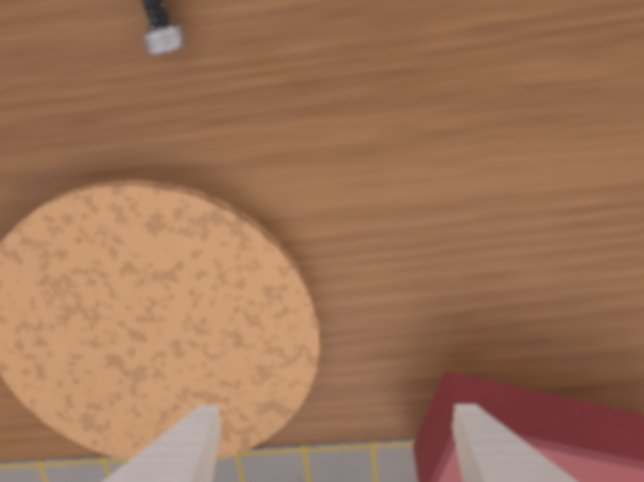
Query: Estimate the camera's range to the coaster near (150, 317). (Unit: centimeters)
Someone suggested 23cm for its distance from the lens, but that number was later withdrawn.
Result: 15.7cm
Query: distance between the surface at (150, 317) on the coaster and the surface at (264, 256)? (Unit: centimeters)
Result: 3.6cm
